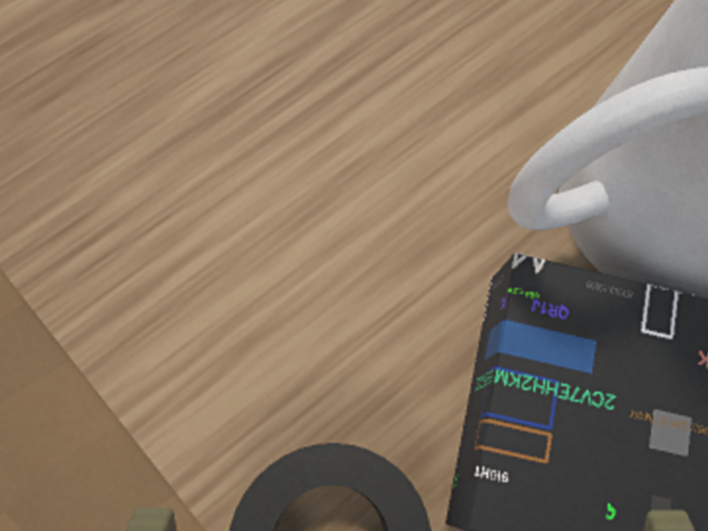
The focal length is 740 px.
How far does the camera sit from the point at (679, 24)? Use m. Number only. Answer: 0.17
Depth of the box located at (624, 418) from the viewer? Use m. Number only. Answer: 0.2
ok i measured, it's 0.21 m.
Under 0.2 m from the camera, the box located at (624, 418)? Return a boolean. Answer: false
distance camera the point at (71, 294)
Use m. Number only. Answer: 0.25
